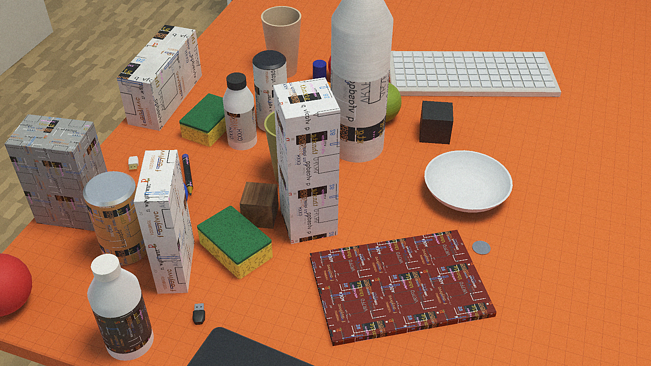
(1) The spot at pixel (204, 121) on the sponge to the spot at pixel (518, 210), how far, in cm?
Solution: 51.2 centimetres
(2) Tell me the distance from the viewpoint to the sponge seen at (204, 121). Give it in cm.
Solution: 113 centimetres
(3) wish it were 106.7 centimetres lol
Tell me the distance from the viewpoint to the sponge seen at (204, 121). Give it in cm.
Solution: 113 centimetres
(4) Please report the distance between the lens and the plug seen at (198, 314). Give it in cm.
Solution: 88.4 centimetres
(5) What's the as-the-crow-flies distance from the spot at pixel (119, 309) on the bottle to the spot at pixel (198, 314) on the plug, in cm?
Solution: 12.8 centimetres
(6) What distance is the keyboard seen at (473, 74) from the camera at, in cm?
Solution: 126.5 centimetres
